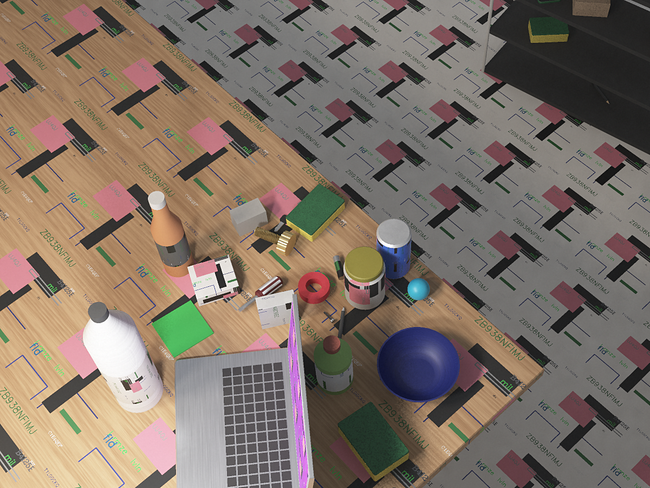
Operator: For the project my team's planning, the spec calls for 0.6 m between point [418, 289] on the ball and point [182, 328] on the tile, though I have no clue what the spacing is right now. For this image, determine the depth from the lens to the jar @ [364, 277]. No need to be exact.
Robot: 1.7 m
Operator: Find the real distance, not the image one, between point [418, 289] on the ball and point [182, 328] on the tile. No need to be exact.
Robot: 0.5 m
